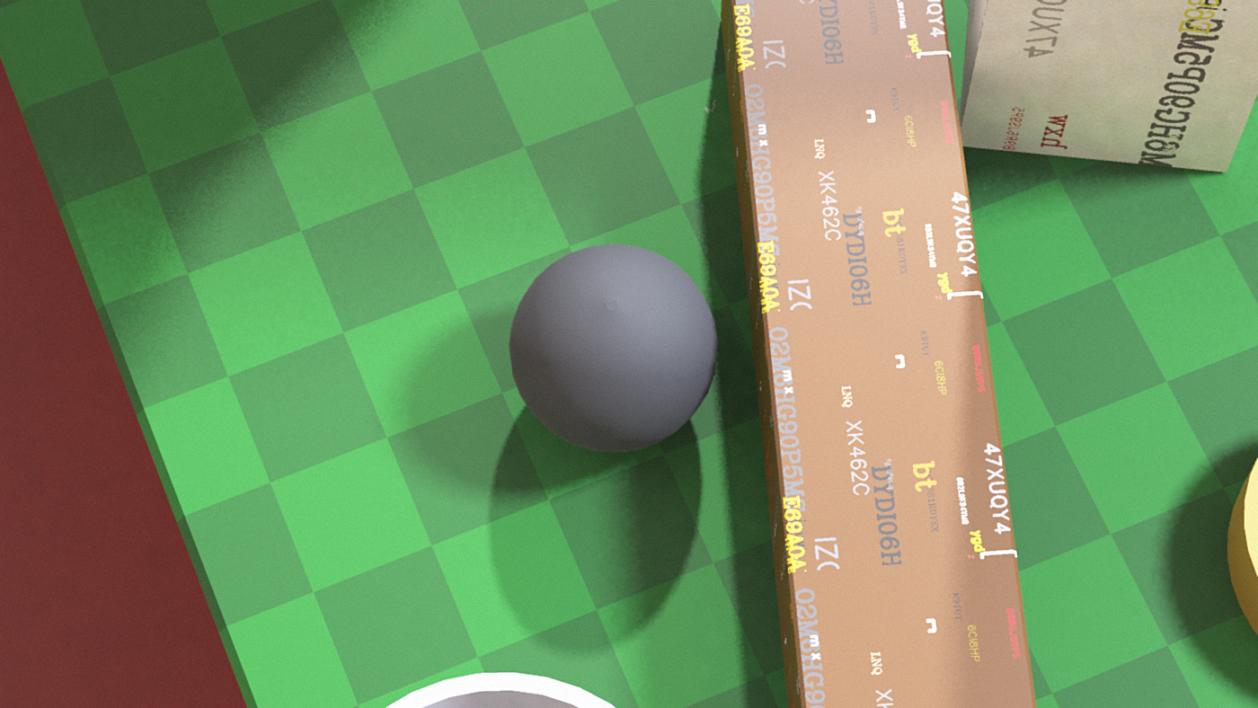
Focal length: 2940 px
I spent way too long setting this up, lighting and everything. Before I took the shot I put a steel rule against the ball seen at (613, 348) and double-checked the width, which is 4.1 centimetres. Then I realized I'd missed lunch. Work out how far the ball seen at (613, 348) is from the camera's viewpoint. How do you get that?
Physical size = 4.1 cm (your figure)
Endpoints: (539, 421), (686, 274)
Apparent size = √((686 - 539)² + (421 - 274)²) = 208 px
Depth = focal length × physical size / apparent size = 2940 × 4.1 / 208 = 58.0 cm
